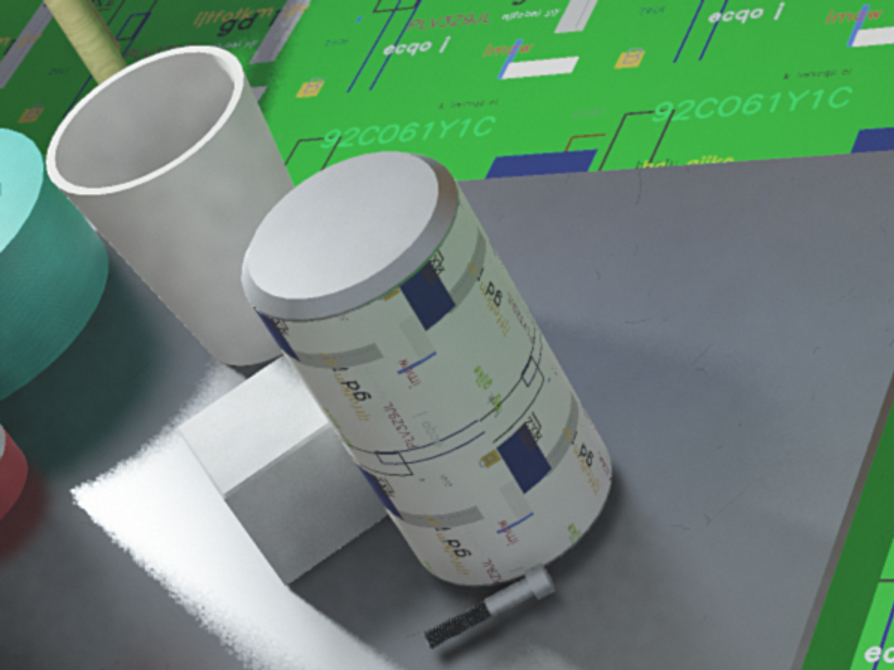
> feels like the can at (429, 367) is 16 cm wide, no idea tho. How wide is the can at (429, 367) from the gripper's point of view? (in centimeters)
6.4 cm
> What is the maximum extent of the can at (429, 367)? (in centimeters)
13.3 cm
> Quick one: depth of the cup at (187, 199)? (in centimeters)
84.5 cm
